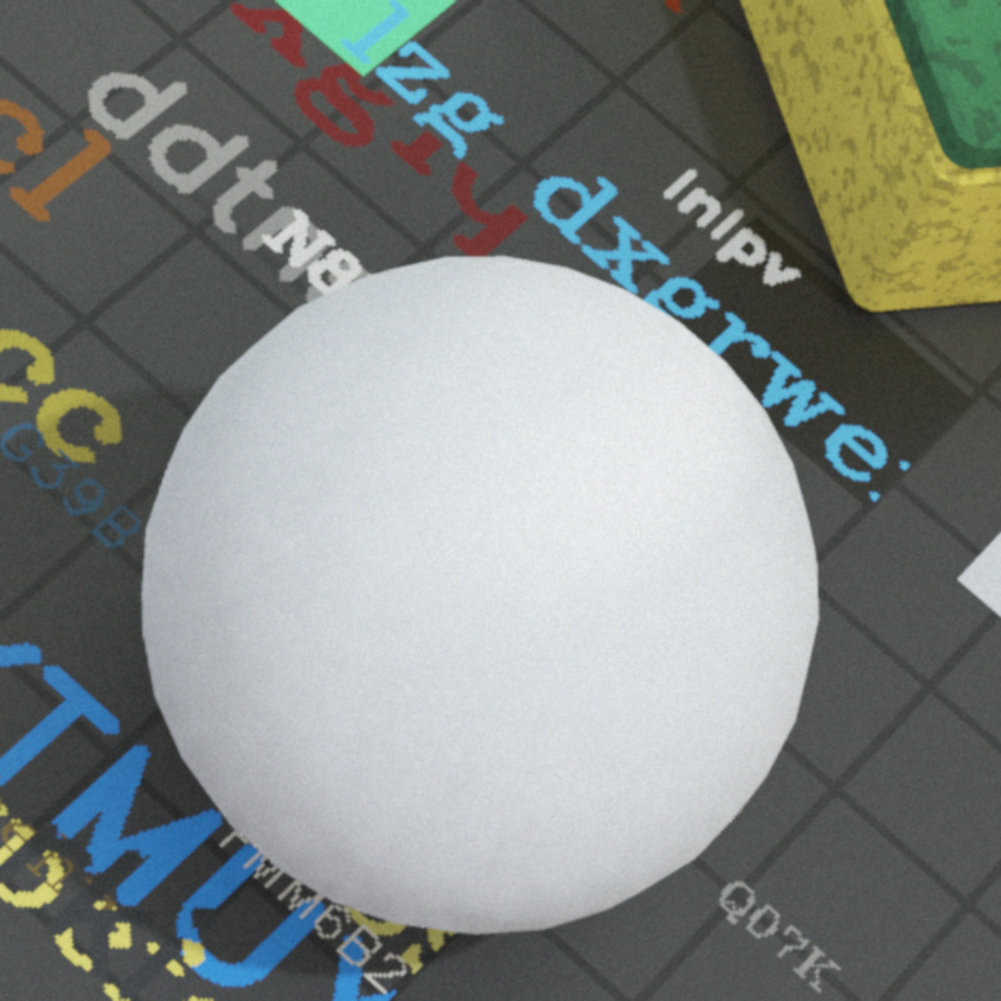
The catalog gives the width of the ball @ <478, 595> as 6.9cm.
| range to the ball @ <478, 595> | 40.2cm |
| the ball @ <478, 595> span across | 6.9cm |
